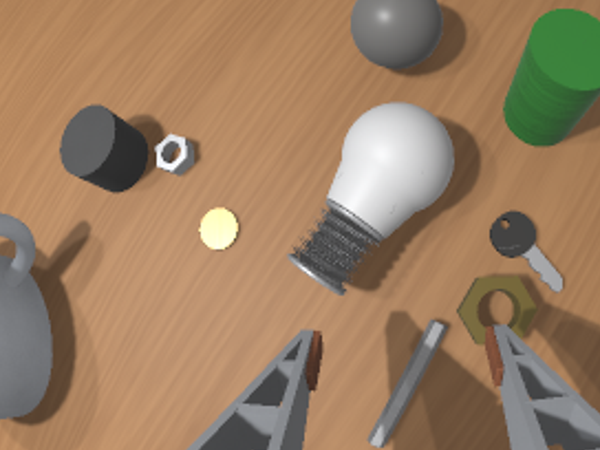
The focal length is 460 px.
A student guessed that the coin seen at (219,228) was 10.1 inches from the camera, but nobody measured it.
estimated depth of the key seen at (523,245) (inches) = 6.5
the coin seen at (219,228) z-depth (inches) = 7.9
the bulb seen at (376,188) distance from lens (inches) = 6
